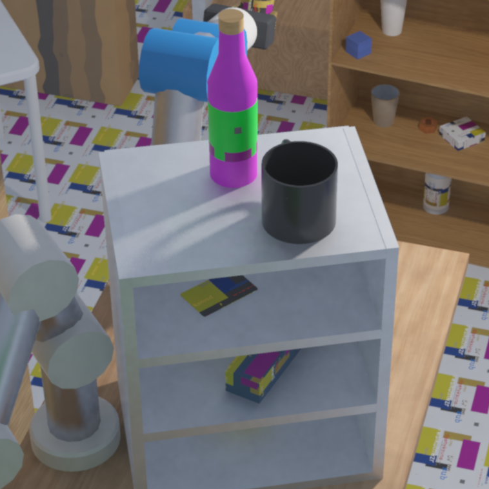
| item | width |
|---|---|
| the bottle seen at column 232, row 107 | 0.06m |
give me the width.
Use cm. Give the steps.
True size ≈ 6.0 cm (given)
Answer: 6.0 cm
